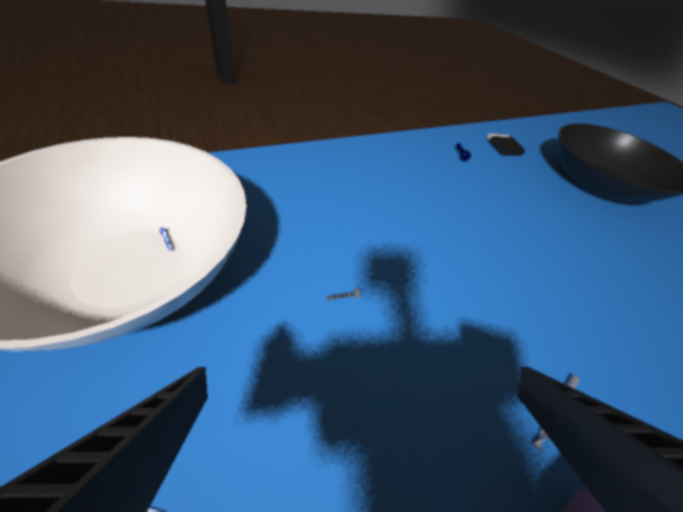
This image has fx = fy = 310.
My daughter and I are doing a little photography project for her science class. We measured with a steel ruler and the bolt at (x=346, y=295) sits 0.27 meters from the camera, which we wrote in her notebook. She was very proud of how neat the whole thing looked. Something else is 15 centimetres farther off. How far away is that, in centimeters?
42 centimetres
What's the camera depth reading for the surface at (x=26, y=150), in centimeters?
approximately 191.1 centimetres
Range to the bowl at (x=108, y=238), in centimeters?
approximately 28.1 centimetres
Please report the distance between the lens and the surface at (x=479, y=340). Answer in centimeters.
approximately 26.3 centimetres
